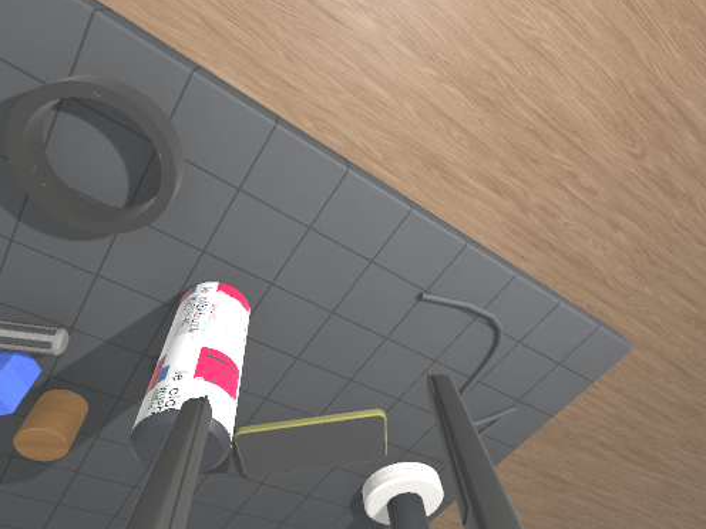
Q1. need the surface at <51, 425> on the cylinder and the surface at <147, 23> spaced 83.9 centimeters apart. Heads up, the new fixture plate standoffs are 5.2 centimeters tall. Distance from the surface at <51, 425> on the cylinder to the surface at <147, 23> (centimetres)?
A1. Around 81.3 centimeters, point to point.

